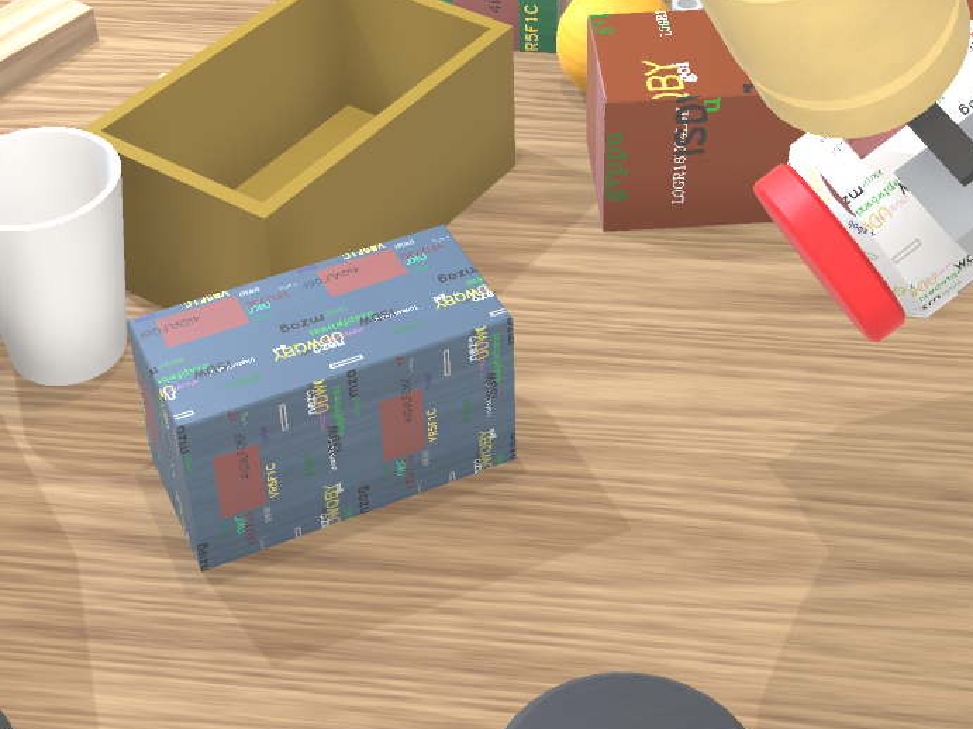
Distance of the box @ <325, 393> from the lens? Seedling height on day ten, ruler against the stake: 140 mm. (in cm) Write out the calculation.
True span ≈ 9.5 cm
Edge pixels: (296, 269), (369, 510)
Span in the image = √((369 - 296)² + (510 - 269)²) = 252 px
Focal length ≈ 1790 px
Distance = focal length · true span / span in the image = 1790 · 9.5 / 252 = 67.5 cm
